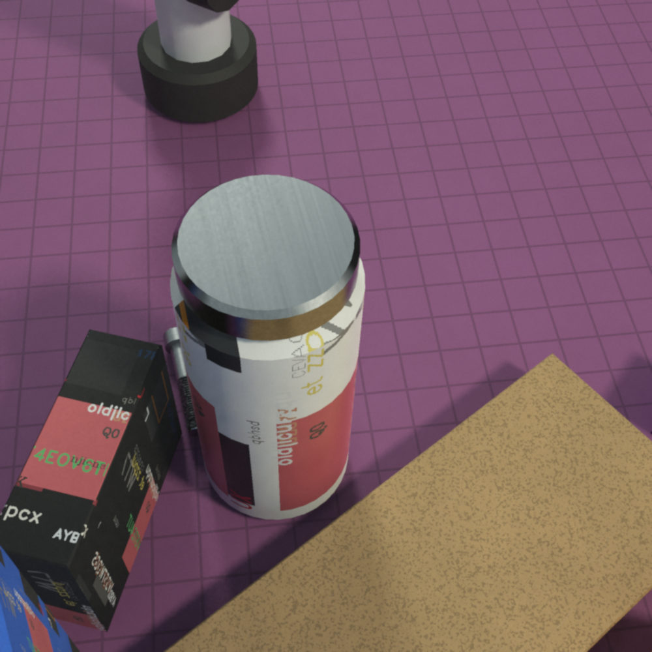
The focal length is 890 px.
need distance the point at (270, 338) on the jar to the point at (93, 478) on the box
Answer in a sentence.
They're about 0.092 m apart.

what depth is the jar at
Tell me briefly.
Maybe 0.268 m.

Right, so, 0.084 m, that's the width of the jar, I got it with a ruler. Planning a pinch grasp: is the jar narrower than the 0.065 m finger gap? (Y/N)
N

